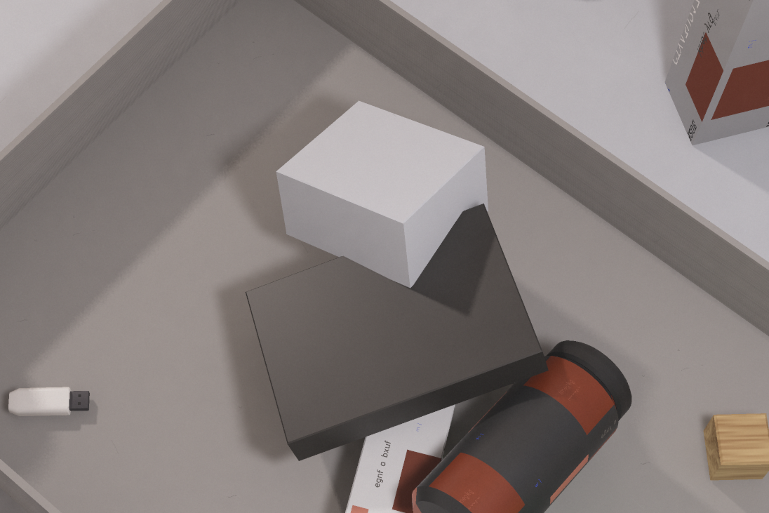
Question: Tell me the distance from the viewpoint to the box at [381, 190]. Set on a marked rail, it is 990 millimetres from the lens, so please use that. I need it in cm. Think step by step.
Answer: Distance ≈ 99.0 cm (given)
So the depth is 99.0 cm.
